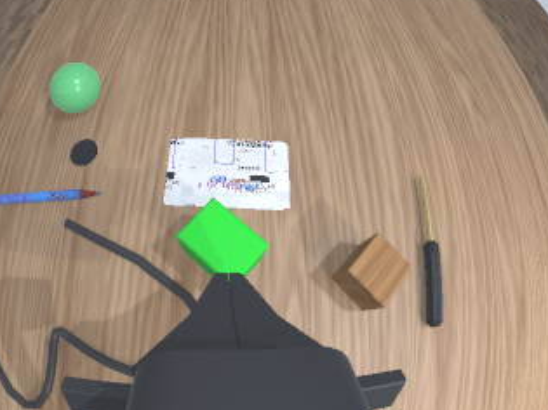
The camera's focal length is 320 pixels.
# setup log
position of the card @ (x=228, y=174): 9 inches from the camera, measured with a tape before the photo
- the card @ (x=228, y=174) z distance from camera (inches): 9
